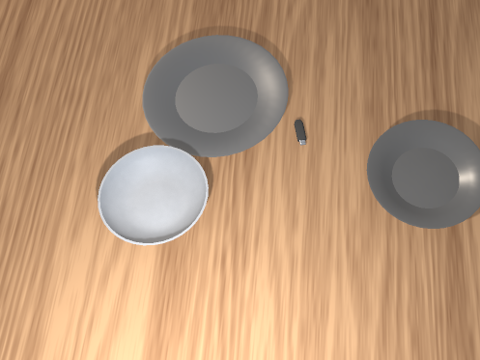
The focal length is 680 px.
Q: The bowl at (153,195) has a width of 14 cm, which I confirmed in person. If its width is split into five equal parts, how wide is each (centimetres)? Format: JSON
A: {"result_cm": 2.8}
